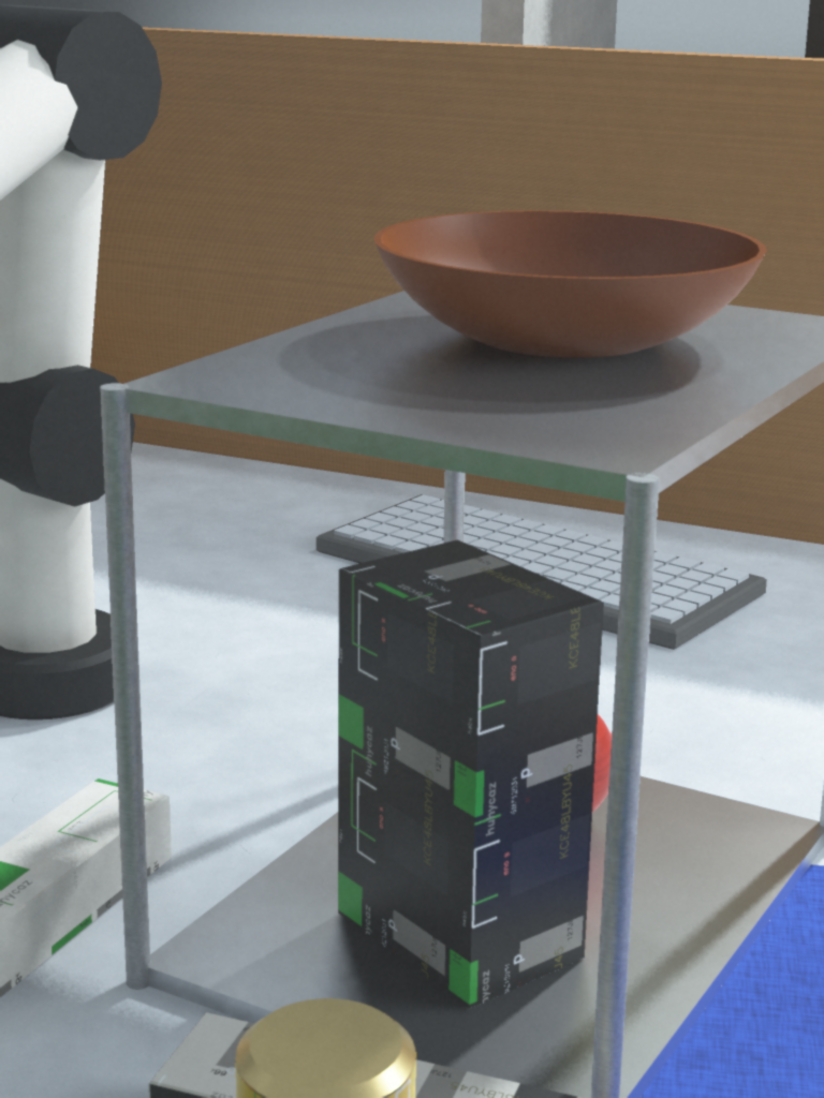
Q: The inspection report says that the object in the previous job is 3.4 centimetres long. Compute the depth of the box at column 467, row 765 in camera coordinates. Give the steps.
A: Physical size: about 19.9 cm
Endpoints: (471, 545), (471, 1007)
Size in pixels = 1007 - 545 = 462 px
Focal length: about 1800 px
Depth = focal length * physical size / size in pixels = 1800 * 19.9 / 462 = 77.5 cm
